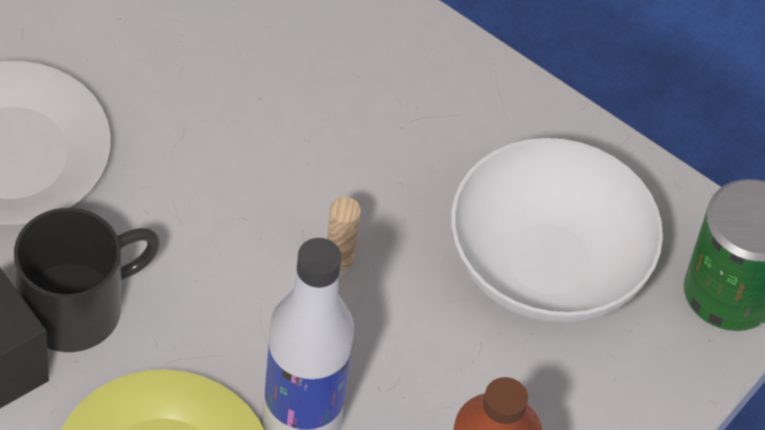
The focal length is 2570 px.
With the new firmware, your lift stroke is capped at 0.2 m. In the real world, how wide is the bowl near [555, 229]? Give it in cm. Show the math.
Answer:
Depth: about 200.4 cm
Edge pixels: (452, 210), (660, 251)
Size in the image = sqrt((660 - 452)^2 + (251 - 210)^2) = 212 px
Real size = depth * size in the image / focal length = 200.4 * 212 / 2570 = 16.5 cm
